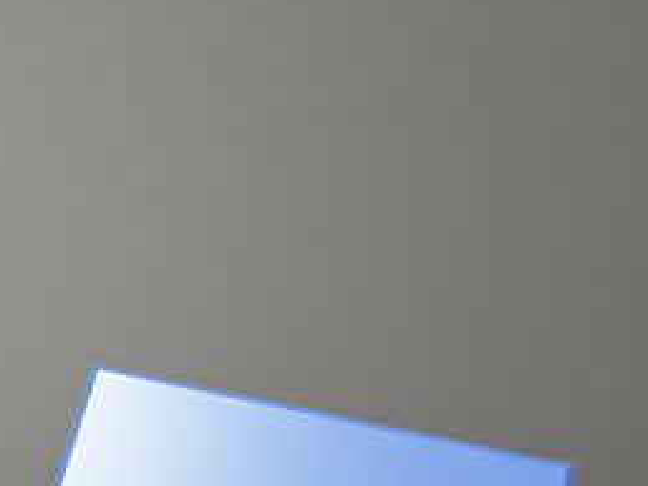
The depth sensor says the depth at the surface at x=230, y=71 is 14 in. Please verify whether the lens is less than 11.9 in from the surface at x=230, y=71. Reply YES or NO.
NO

